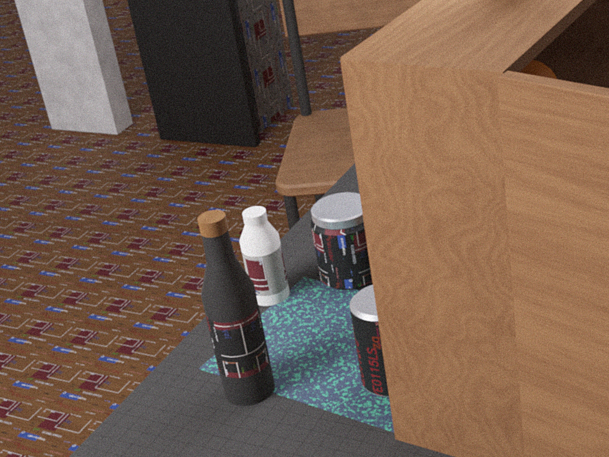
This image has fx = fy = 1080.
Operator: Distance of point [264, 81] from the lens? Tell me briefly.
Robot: It's 150.3 inches away.
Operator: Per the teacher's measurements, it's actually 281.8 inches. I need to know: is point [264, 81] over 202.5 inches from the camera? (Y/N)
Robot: Y
